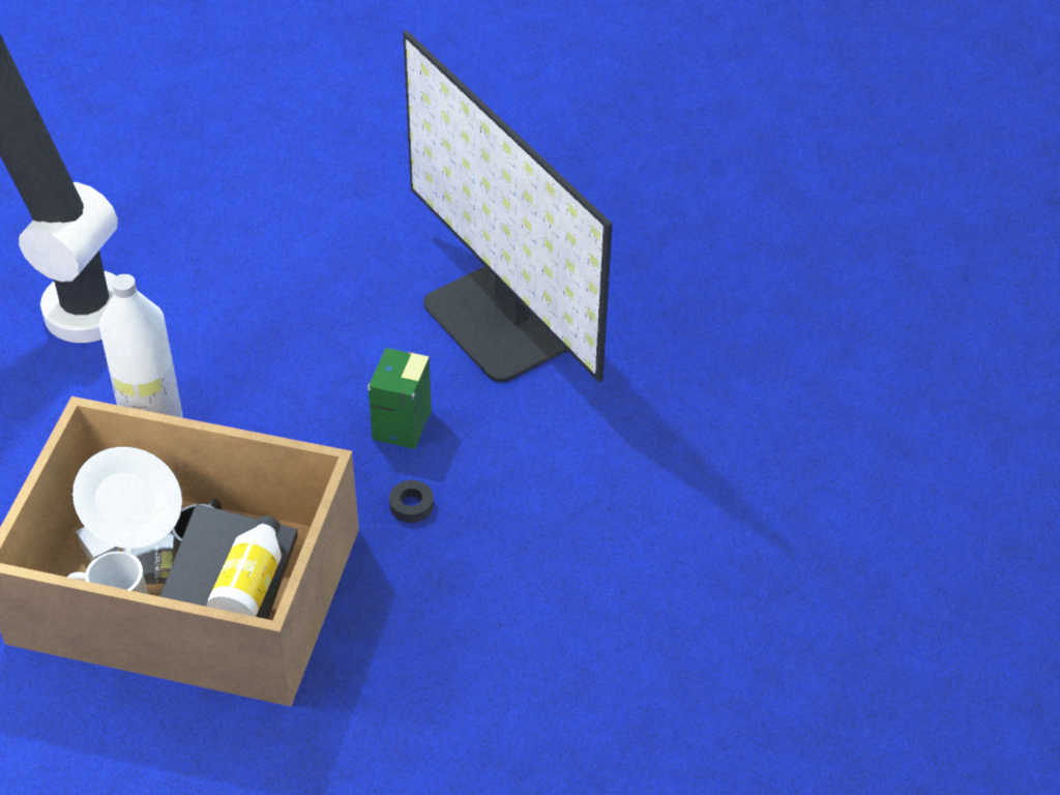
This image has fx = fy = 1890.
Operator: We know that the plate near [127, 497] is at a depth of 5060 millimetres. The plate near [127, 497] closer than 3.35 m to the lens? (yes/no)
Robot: no
